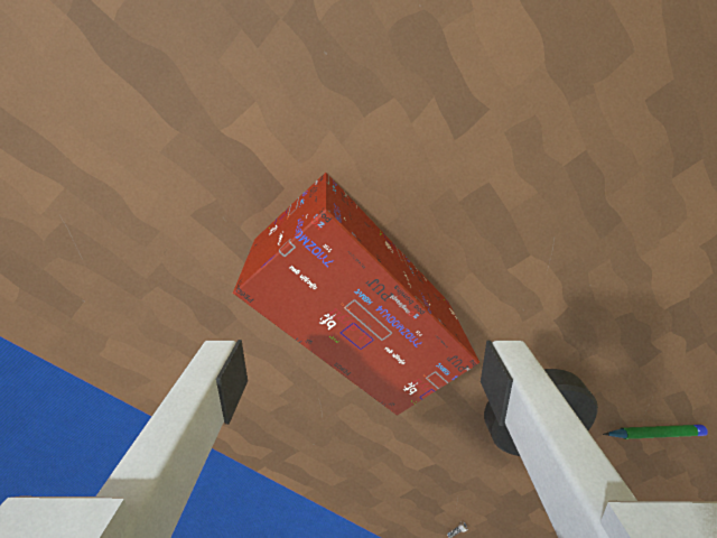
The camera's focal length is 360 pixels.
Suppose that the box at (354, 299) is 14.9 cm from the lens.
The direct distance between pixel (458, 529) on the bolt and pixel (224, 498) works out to 156.7 cm.
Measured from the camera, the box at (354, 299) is 14.9 cm away.
